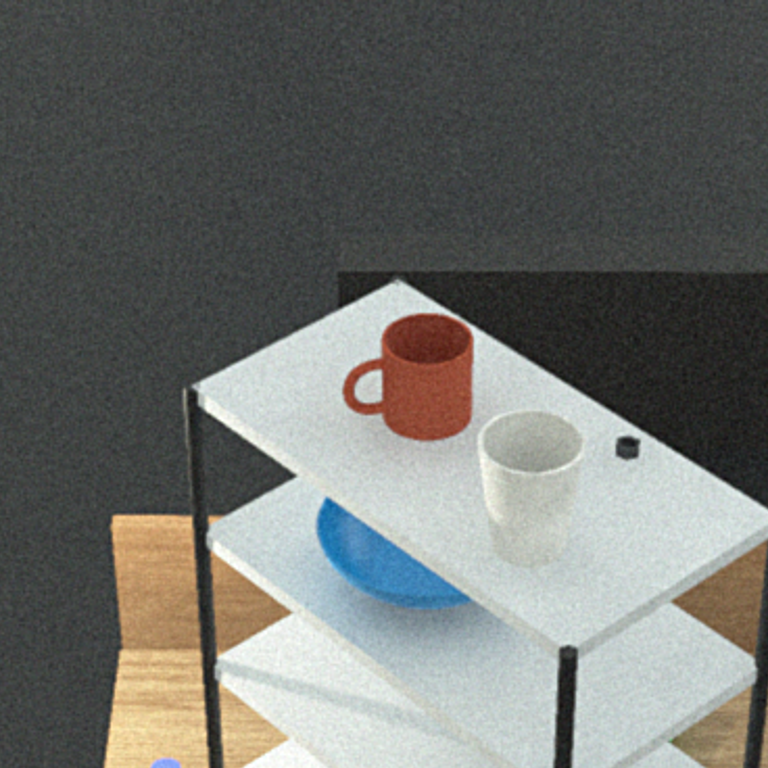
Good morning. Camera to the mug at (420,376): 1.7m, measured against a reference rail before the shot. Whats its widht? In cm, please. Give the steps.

Depth ≈ 170.0 cm (as stated)
Edges: (347, 376), (472, 376)
Apparent size = 472 - 347 = 125 px
Focal length ≈ 2690 px
Actual size = depth × apparent size / focal length = 170.0 × 125 / 2690 = 7.9 cm
